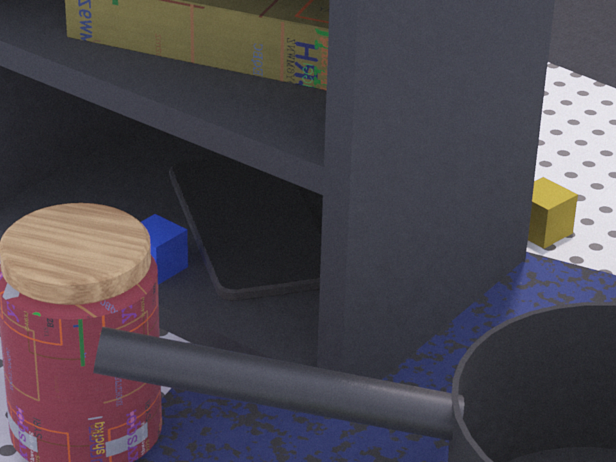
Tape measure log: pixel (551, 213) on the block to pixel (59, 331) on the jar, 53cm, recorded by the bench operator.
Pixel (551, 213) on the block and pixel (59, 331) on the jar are 53cm apart.
